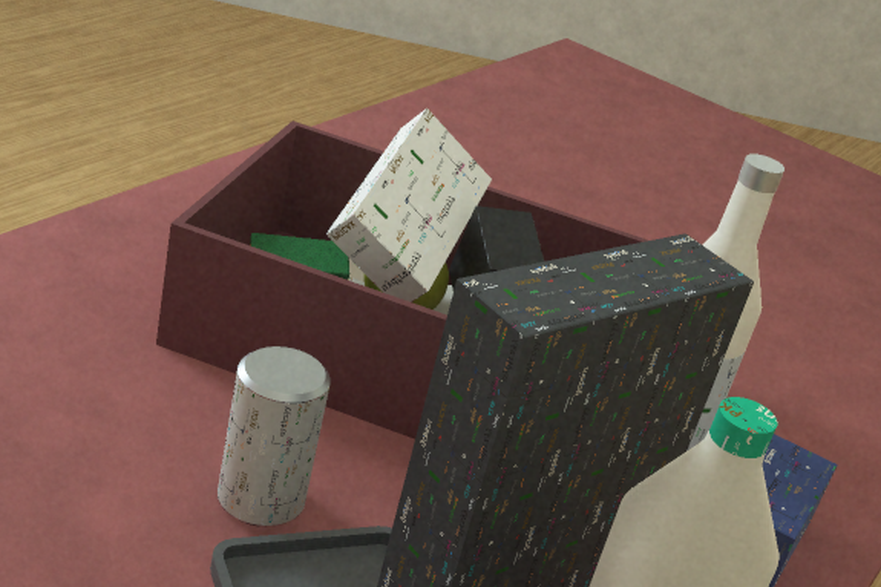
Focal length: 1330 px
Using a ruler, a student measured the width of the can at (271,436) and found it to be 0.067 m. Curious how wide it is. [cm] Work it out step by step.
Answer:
Physical span = 6.7 cm (from the question)
So the width is 6.7 cm.
